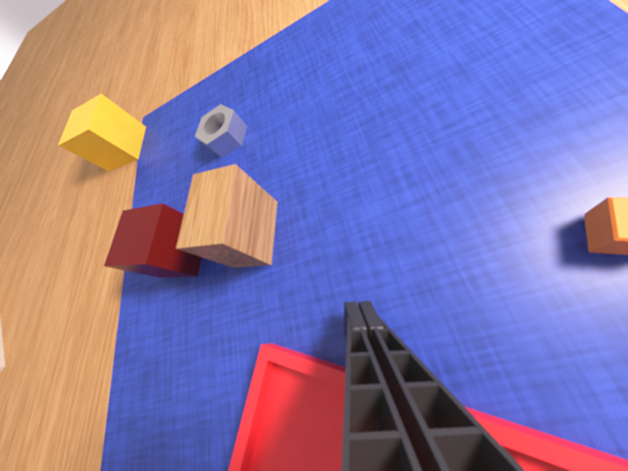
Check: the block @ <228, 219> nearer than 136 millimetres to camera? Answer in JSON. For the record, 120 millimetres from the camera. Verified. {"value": true}
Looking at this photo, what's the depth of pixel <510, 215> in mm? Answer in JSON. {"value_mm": 114}
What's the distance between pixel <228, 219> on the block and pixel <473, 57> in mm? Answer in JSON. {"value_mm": 169}
